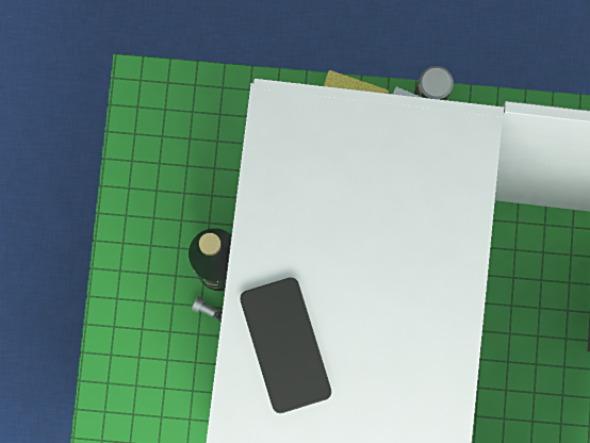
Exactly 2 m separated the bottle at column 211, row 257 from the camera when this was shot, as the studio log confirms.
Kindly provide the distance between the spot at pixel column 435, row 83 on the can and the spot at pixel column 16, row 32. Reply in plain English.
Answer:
Straight line: 1.17 m.
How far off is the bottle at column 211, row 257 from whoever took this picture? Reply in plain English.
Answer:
It's 2 m away.
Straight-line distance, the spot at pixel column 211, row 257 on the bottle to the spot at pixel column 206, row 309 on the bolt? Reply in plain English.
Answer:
0.25 m
